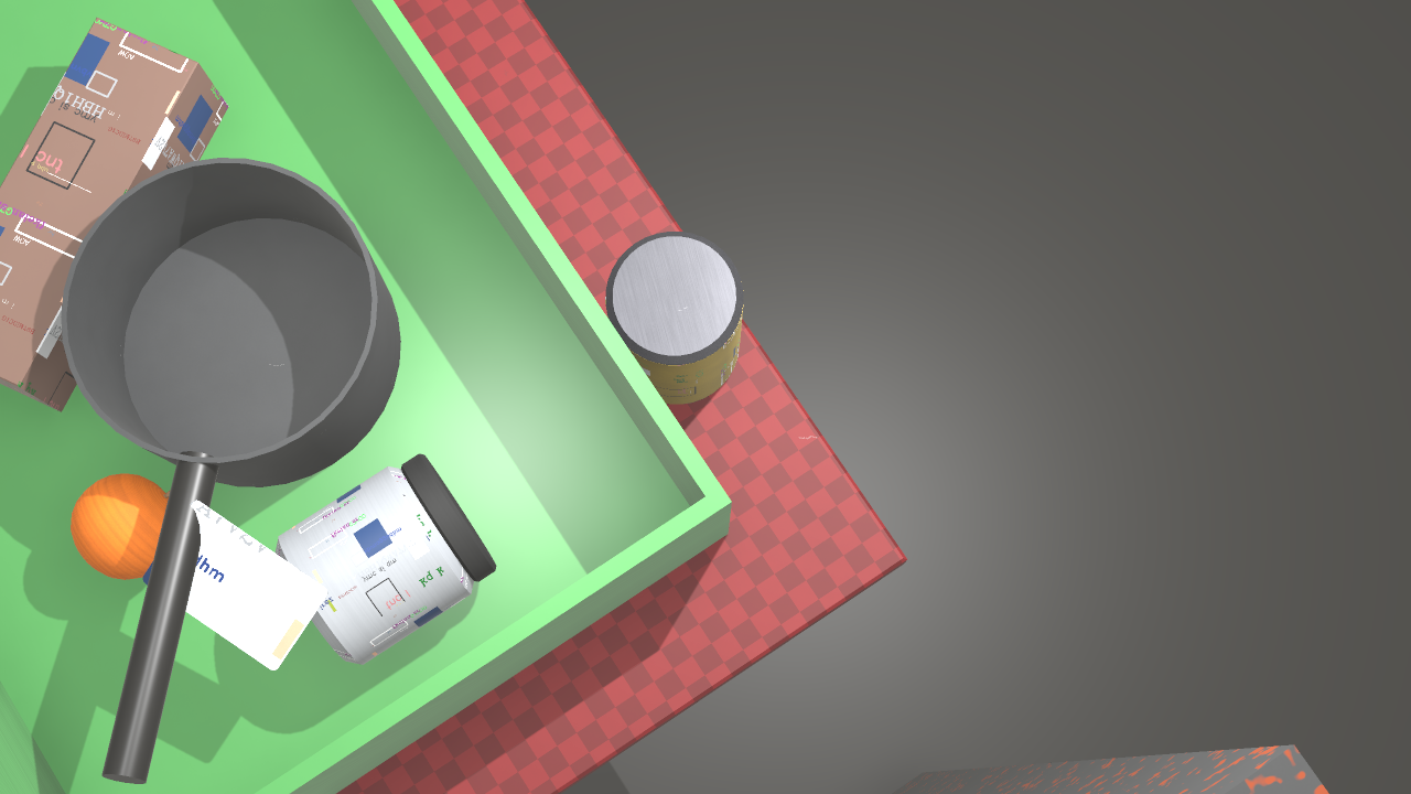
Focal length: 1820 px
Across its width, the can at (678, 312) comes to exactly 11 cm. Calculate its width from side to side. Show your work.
Actual size ≈ 11.0 cm, as given
Answer: 11.0 cm
